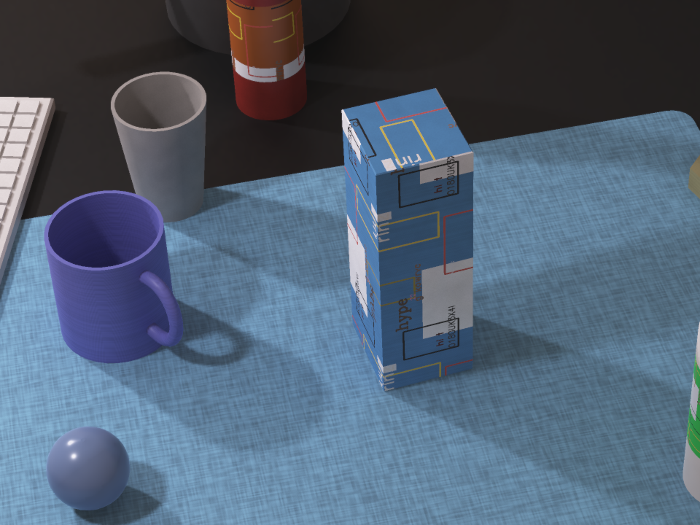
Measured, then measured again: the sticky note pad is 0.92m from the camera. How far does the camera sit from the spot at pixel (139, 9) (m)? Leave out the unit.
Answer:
1.83
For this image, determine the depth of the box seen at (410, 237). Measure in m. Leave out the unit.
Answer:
1.38
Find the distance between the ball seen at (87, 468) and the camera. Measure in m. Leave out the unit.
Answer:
1.36
